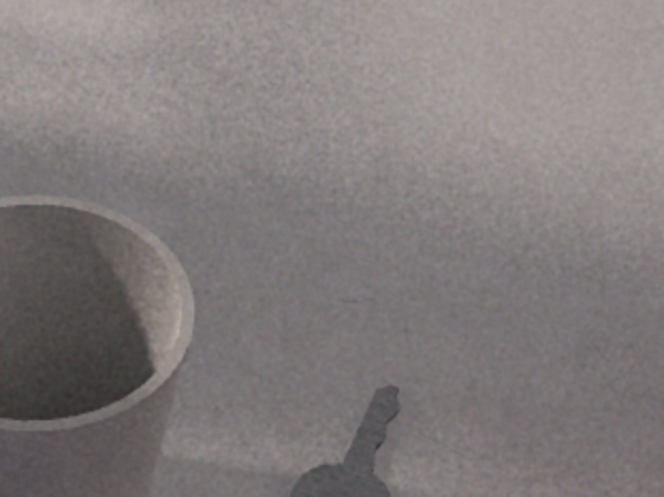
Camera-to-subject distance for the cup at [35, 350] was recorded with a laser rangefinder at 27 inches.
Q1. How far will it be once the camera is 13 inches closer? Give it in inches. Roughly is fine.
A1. That comes to 14 inches.

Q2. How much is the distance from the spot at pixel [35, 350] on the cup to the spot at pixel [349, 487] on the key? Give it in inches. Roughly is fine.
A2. Going straight from the spot at pixel [35, 350] on the cup to the spot at pixel [349, 487] on the key covers 3 inches.

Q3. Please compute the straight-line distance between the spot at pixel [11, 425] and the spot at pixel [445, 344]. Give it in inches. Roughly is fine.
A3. Taking depth into account, the spot at pixel [11, 425] and the spot at pixel [445, 344] are 7 inches apart.

